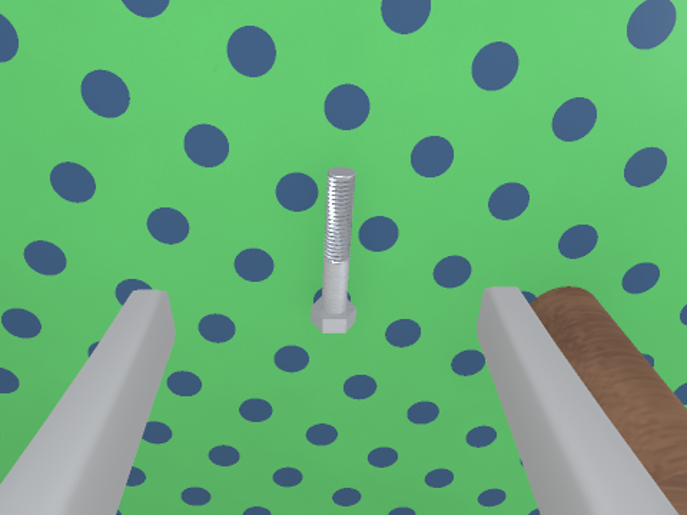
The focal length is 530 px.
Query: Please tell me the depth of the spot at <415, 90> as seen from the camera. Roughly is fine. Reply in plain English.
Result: About 14 centimetres from the camera.
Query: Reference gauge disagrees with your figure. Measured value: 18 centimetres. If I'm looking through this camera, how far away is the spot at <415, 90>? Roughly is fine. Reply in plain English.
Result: No need to estimate: it's 18 centimetres.
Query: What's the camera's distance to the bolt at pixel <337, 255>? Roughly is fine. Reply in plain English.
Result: 20 centimetres from the camera.
